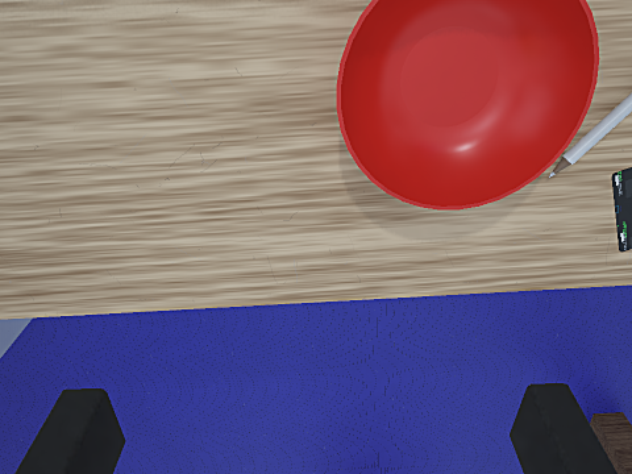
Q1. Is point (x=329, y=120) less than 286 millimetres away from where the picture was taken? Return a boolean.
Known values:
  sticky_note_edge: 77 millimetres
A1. false

